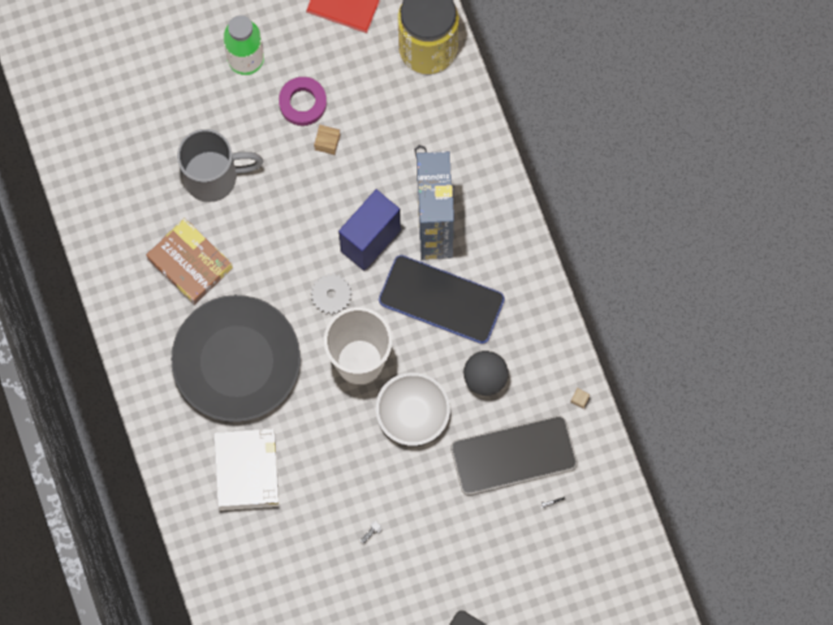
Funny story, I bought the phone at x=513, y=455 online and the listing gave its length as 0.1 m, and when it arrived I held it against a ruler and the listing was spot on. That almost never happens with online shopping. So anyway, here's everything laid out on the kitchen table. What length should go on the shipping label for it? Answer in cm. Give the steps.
Physical size ≈ 10.0 cm (your figure)
Answer: 10.0 cm
